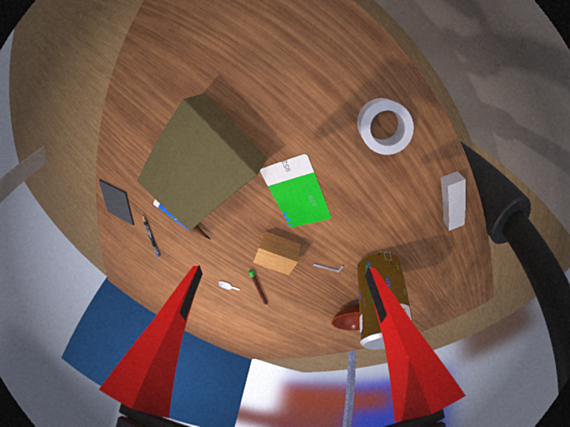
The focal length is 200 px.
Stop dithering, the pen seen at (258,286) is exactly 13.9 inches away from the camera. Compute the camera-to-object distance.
13.9 inches

